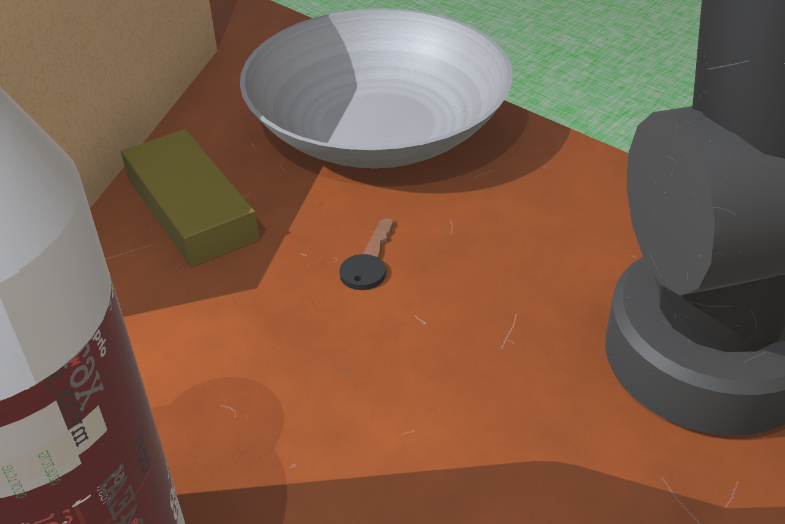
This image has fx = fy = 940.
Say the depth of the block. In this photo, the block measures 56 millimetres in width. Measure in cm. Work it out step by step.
Actual span ~ 5.6 cm, as given
Opposite edges: (156, 219), (222, 172)
Span in pixels = sqrt((222 - 156)**2 + (219 - 172)**2) = 81 px
Depth = focal length * actual span / span in pixels = 940 * 5.6 / 81 = 65.0 cm
